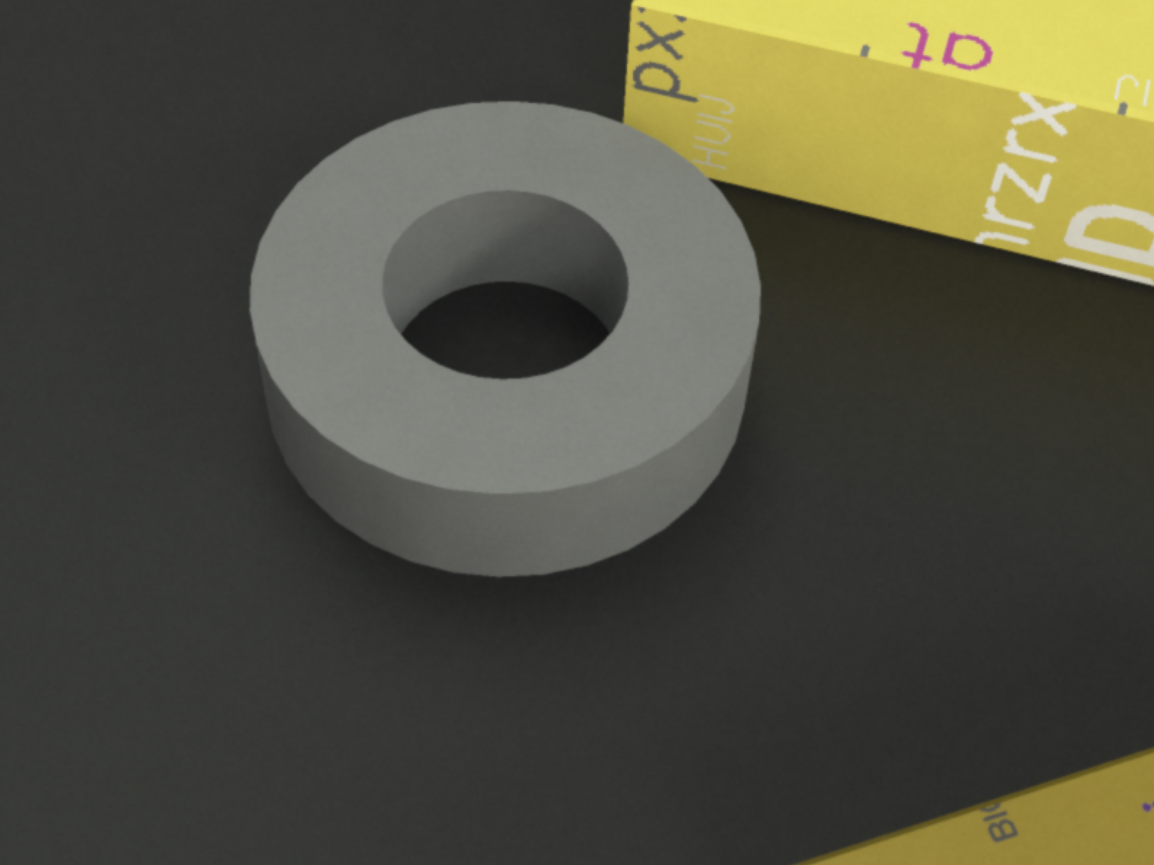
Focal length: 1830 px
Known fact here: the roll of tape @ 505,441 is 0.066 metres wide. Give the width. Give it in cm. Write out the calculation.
Actual size ≈ 6.6 cm (your figure)
There's nothing to calculate: the width is 6.6 cm.
